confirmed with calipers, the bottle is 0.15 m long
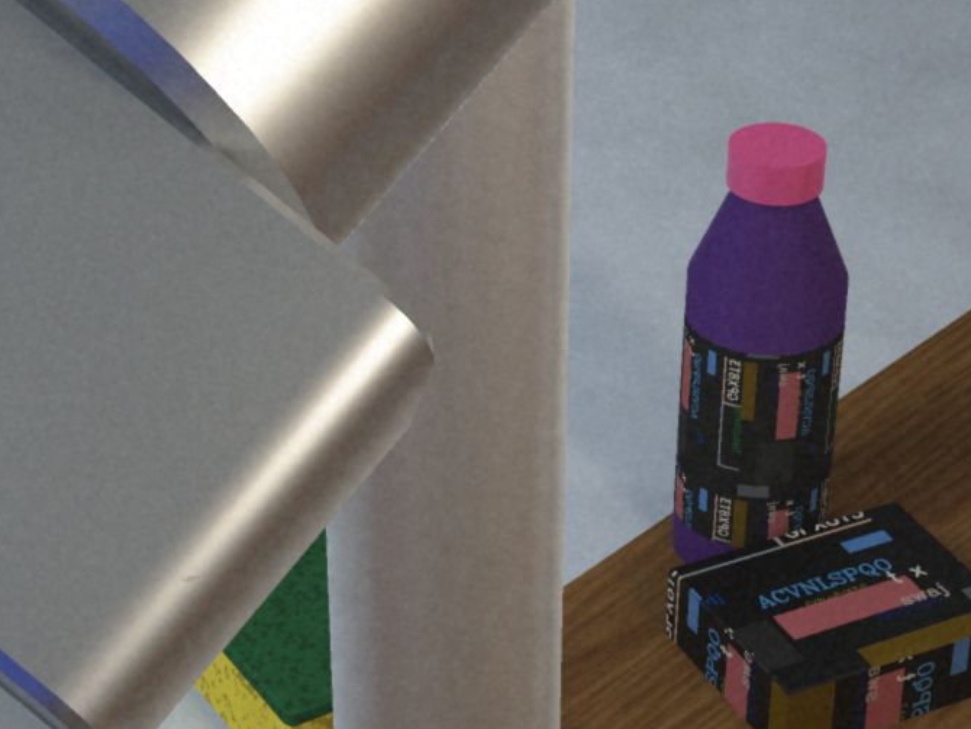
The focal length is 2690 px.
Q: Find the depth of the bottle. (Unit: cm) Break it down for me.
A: Real span ≈ 15.0 cm (given)
Opposite edges: (748, 544), (778, 123)
Apparent span = √((778 − 748)² + (544 − 123)²) = 422 px
Distance = focal length × real span ÷ apparent span = 2690 × 15.0 ÷ 422 = 95.6 cm
